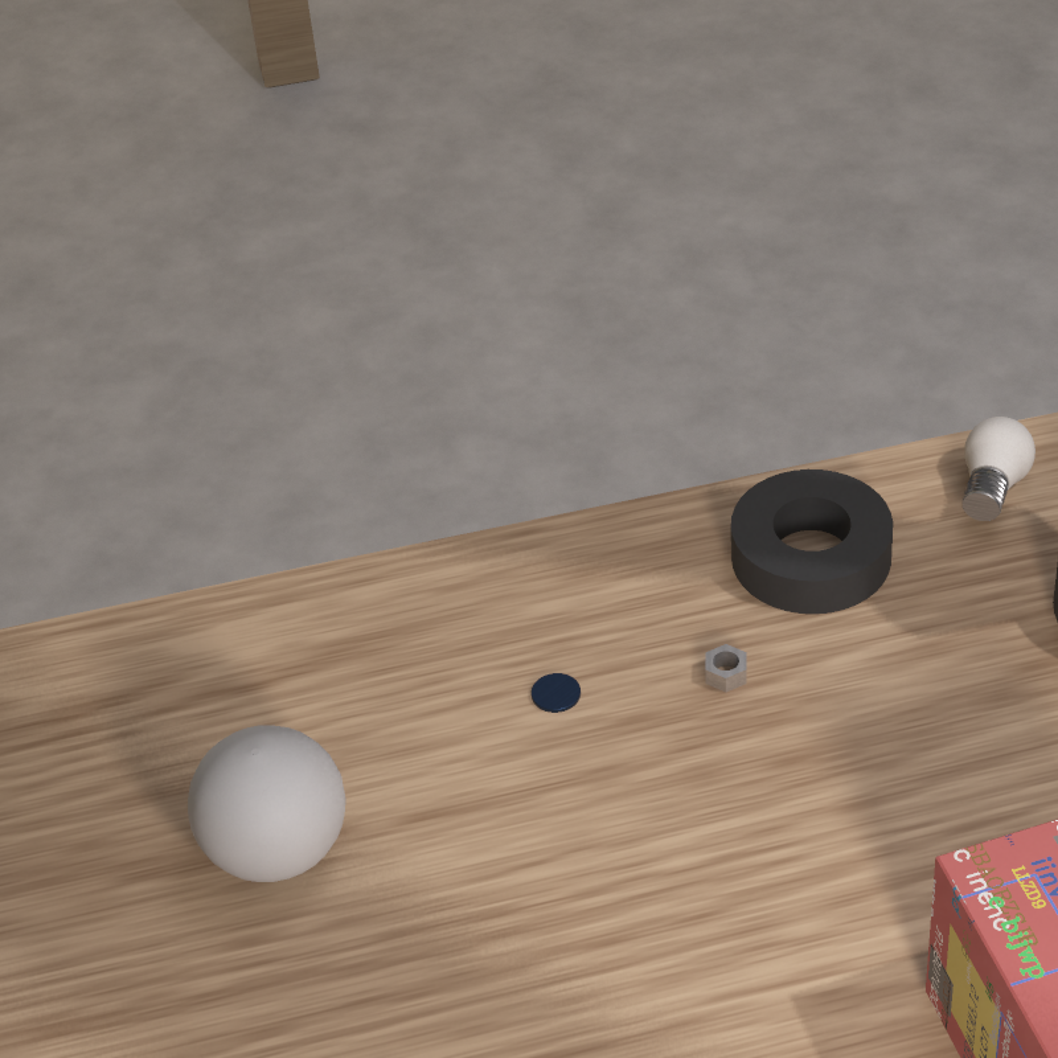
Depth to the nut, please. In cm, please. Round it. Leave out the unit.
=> 94
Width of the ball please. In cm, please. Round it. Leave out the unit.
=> 6
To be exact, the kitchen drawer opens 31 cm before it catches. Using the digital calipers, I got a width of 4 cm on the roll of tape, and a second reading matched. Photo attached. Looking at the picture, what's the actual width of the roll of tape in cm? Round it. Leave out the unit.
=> 4
